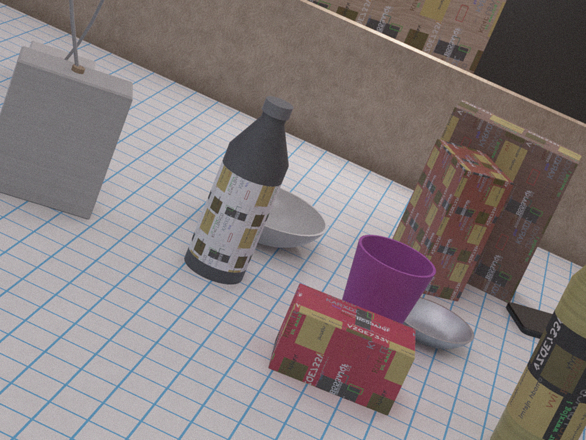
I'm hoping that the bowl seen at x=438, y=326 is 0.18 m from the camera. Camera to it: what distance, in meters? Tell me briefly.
Measured from the camera, the bowl seen at x=438, y=326 is 1.566 m away.
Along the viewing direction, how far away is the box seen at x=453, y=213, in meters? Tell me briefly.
The z-distance from the camera to the box seen at x=453, y=213 is 1.614 m.
